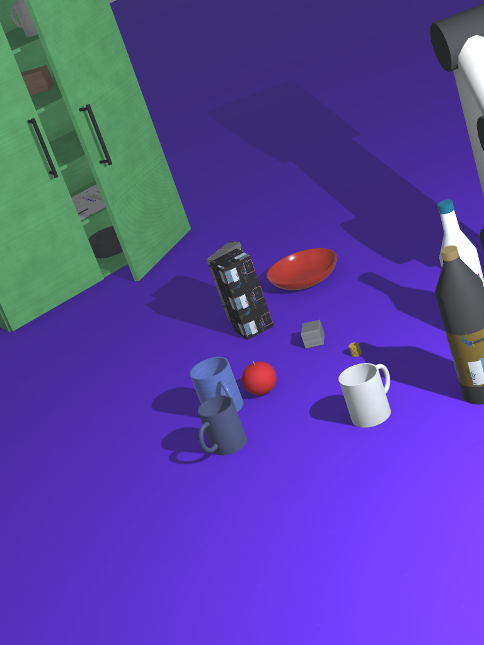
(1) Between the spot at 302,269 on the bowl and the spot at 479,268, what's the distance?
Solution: about 0.68 m
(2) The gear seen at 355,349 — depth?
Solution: about 2.6 m
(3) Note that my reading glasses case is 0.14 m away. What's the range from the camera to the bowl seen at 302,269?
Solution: about 3.06 m
